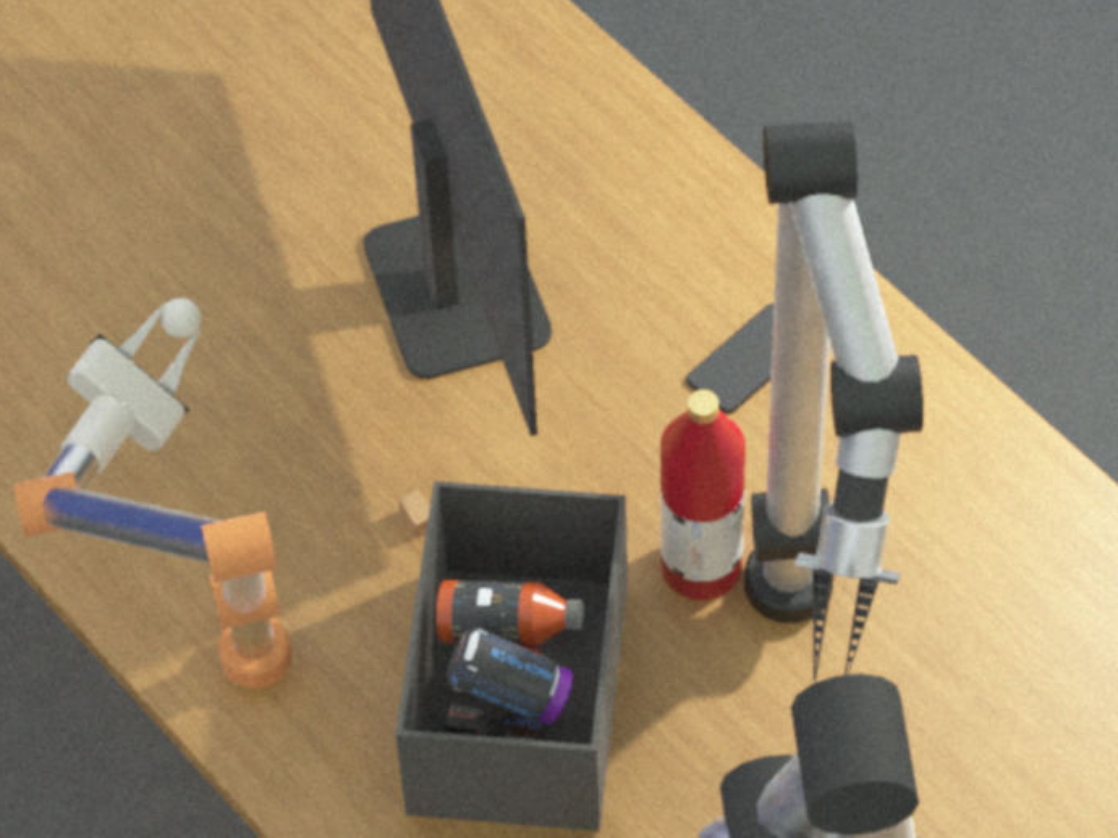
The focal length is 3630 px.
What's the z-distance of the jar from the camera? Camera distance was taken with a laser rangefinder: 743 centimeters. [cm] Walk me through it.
Depth = 743.0 cm (from the question)
There's nothing to calculate: the depth is 743.0 cm.
